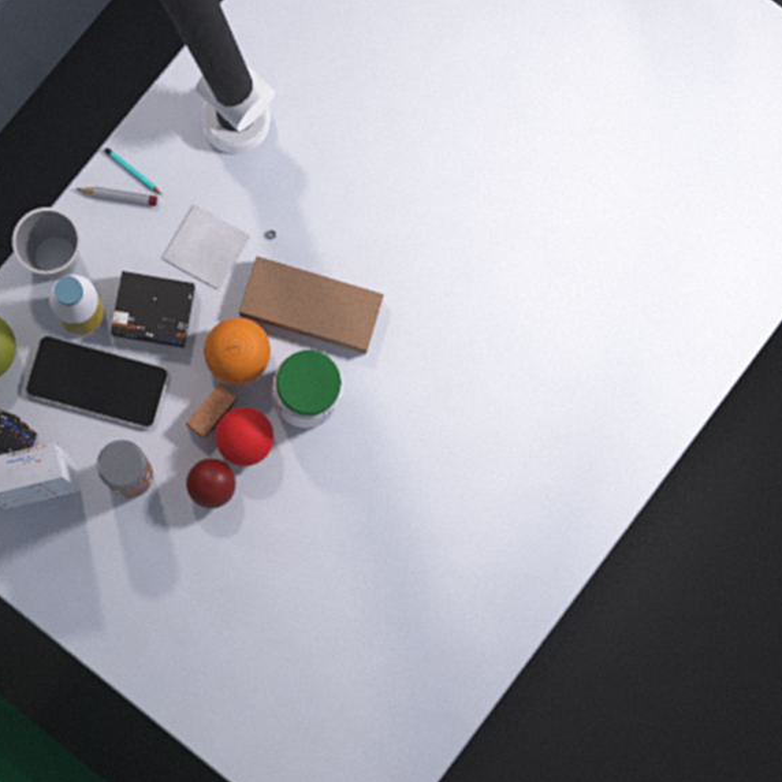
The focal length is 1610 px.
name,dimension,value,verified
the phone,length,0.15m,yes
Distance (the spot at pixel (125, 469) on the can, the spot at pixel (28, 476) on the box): 0.1m.
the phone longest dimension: 0.15m.
